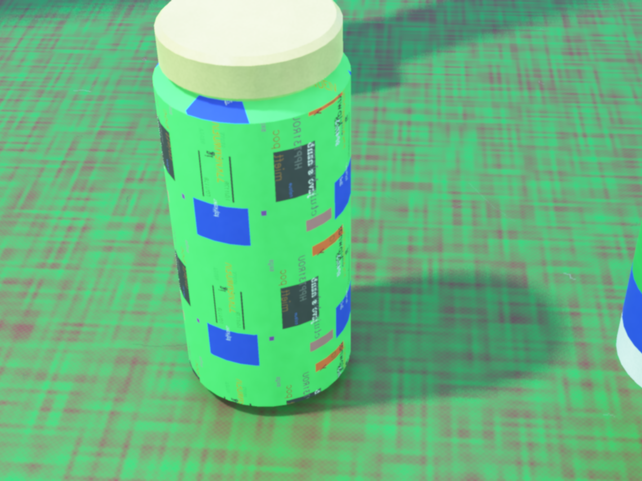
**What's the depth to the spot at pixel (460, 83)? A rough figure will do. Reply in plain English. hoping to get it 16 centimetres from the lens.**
The spot at pixel (460, 83) sits 59 centimetres from the camera.

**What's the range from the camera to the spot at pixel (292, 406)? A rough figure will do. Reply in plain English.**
The spot at pixel (292, 406) sits 40 centimetres from the camera.

